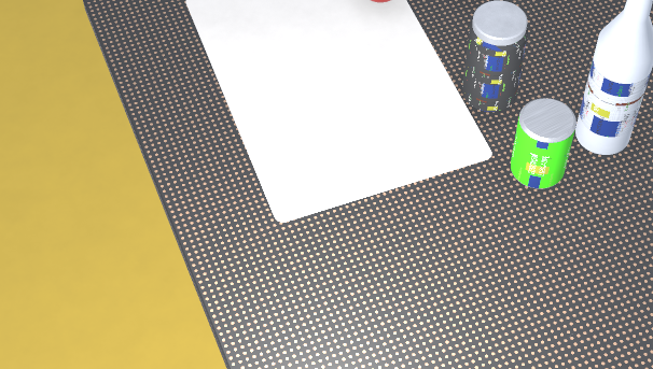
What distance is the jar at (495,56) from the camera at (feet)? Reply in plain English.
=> It's about 5.1ft away.
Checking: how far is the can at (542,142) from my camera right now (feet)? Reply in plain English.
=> The camera is 4.9ft from the can at (542,142).
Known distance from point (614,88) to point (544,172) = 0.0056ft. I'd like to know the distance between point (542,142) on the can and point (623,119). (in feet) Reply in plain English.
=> The distance is about 0.4ft.
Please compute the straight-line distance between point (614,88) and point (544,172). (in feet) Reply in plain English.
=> 0.0056ft can't be right. It looks like about 0.5ft.
